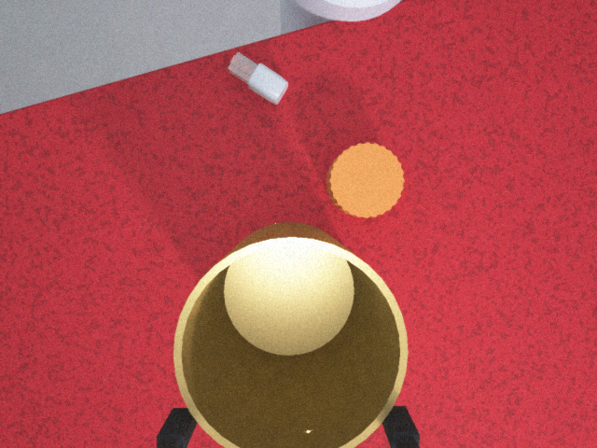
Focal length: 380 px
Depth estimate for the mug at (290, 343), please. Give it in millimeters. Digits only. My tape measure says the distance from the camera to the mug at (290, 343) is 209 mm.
209
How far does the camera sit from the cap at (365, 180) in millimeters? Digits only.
190
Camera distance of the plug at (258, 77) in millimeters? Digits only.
191
